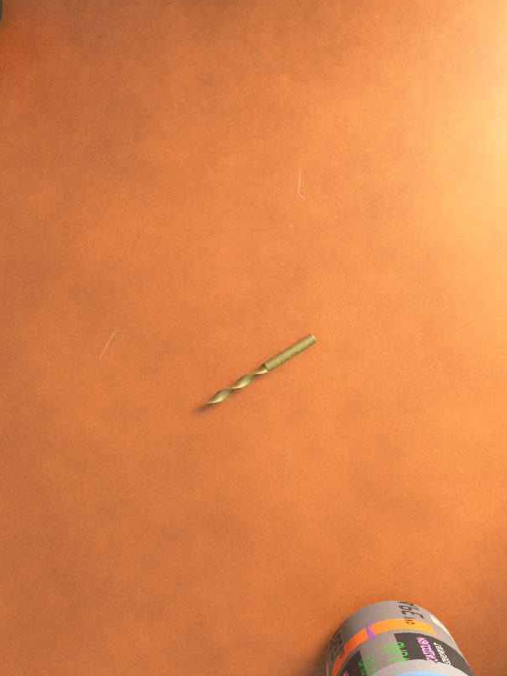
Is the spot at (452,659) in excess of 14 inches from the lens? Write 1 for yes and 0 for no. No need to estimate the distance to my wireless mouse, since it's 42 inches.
1
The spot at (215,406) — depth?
22.6 inches
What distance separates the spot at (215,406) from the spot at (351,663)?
6.6 inches
